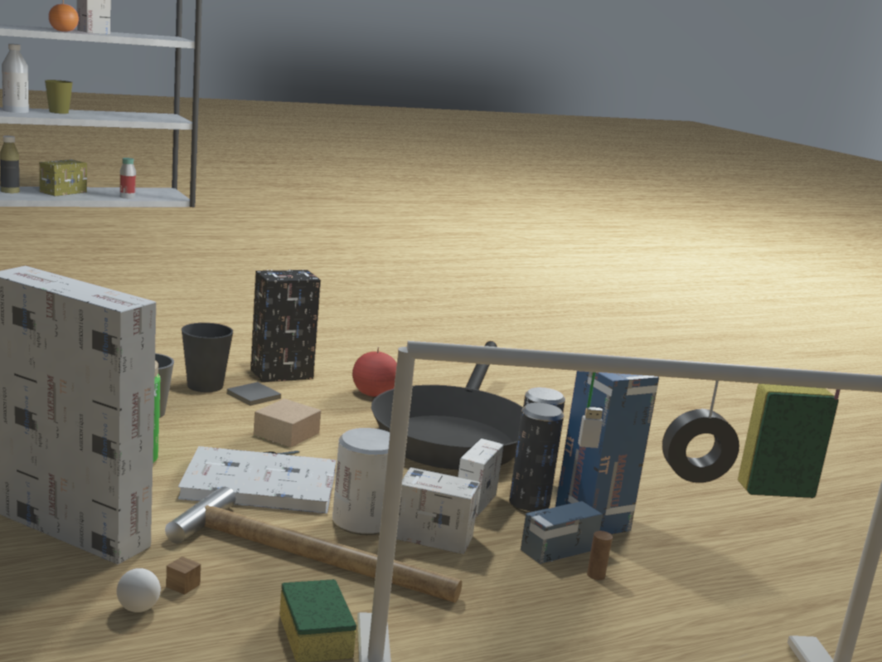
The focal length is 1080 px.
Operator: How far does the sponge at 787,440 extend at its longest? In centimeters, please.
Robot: ~10.3cm
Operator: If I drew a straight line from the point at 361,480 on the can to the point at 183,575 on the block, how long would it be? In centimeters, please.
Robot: ~24.2cm
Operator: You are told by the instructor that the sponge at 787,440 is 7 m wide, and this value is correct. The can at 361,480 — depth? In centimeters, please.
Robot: ~125cm
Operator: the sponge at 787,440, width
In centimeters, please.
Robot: About 7cm, going by the photo. Is 7 m a typo?
